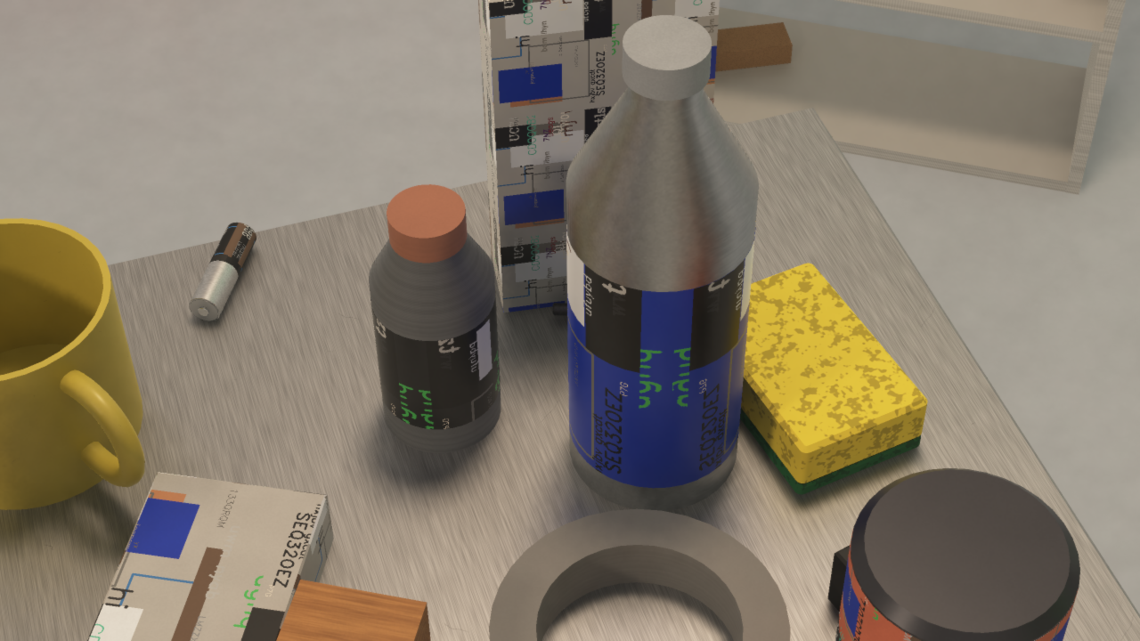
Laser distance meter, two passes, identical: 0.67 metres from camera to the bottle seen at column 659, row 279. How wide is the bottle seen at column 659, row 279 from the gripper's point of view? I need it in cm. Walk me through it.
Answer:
Distance from the camera ≈ 67.0 cm (as stated)
Edges: (566, 263), (752, 263)
Apparent size = 752 - 566 = 186 px
Focal length ≈ 1950 px
Actual size = distance from the camera · apparent size / focal length = 67.0 · 186 / 1950 = 6.4 cm
